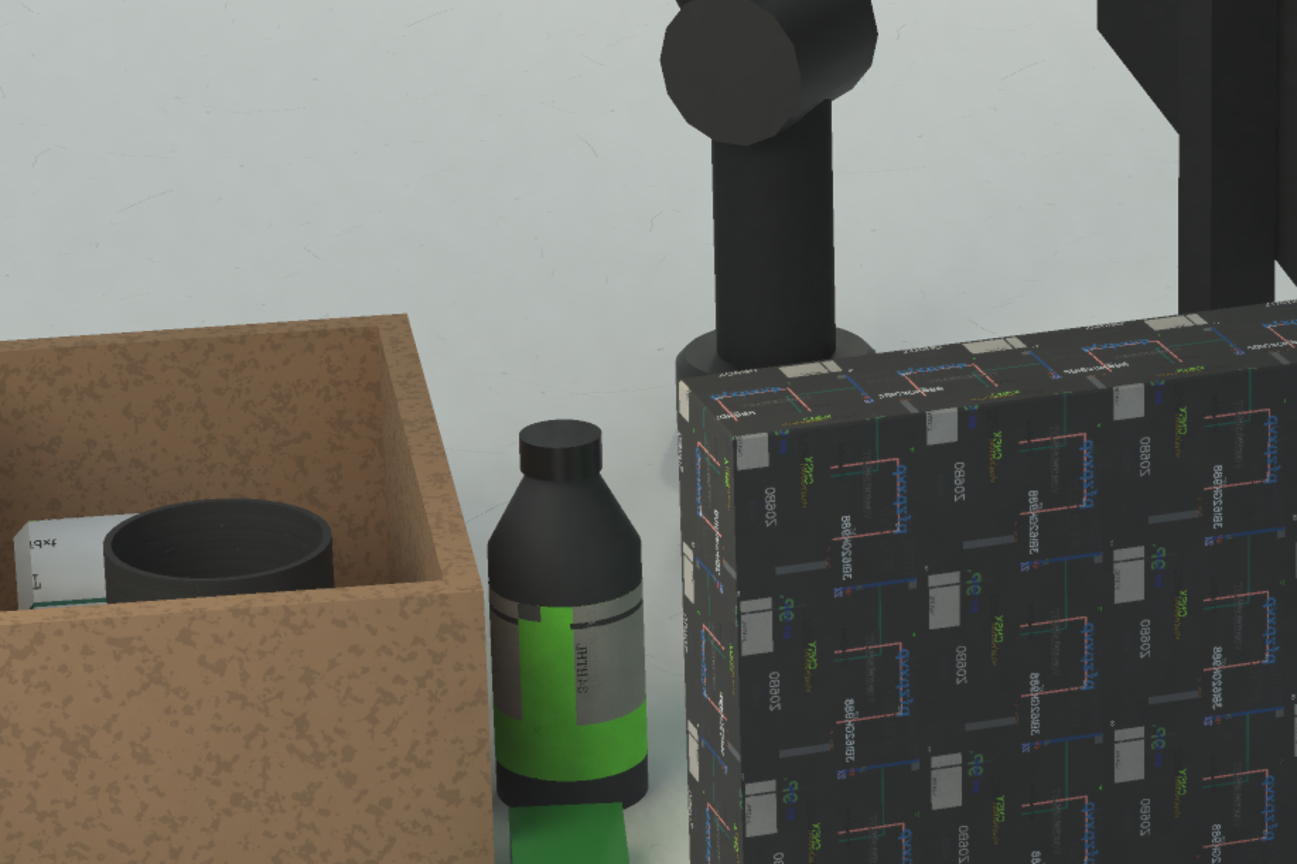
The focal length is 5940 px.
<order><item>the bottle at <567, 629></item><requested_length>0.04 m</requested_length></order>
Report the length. About 0.14 m, I think.
